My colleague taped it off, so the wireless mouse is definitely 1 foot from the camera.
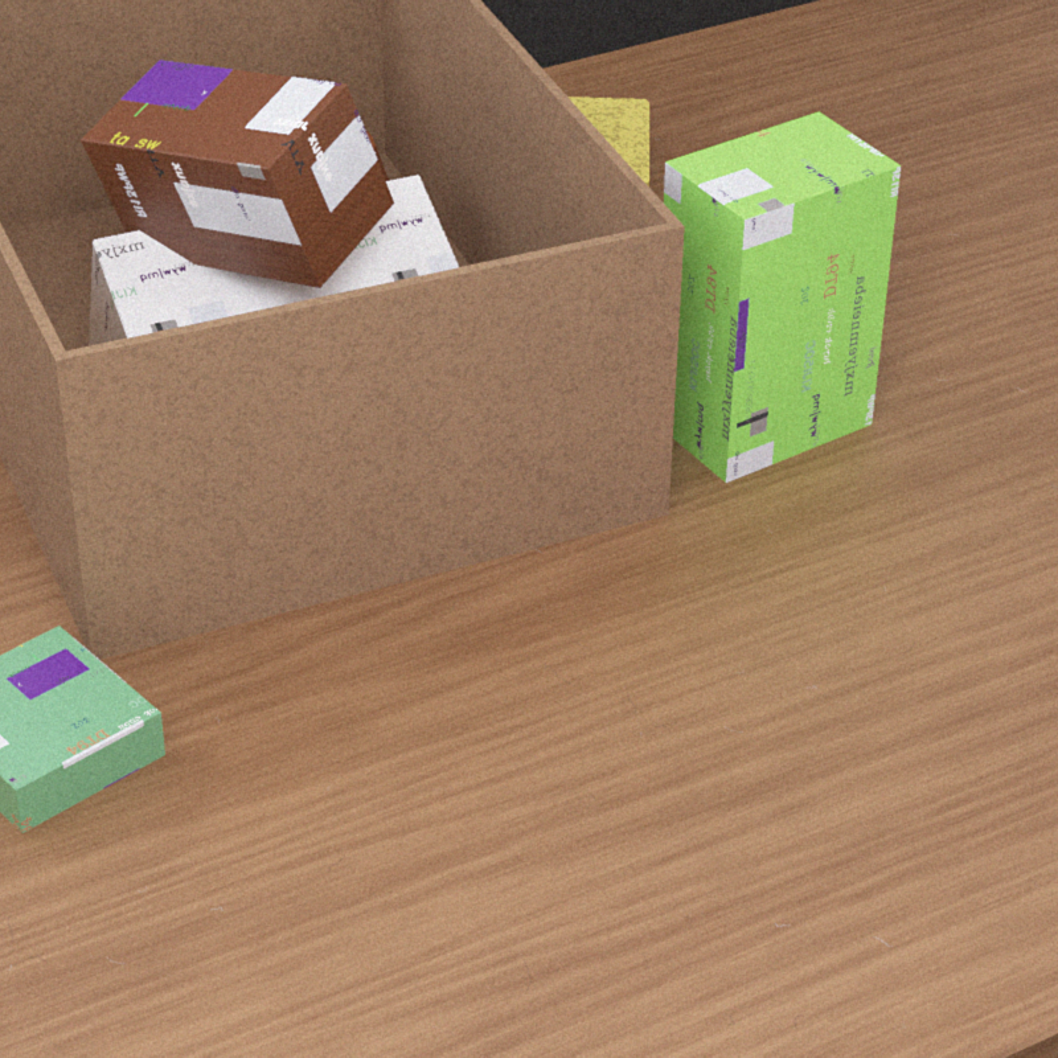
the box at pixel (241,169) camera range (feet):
4
